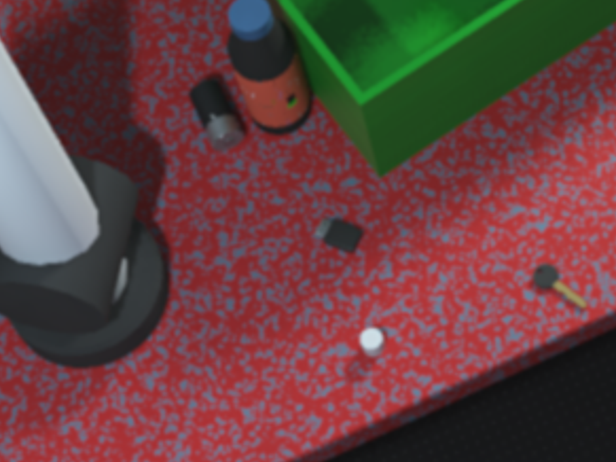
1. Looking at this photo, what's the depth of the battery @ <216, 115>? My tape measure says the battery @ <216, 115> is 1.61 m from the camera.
1.61 m.
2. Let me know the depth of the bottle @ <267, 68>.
Around 1.53 m.
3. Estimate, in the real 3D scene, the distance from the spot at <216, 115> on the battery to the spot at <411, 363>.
Around 0.24 m.
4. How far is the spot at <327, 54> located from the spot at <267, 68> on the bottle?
Around 0.05 m.
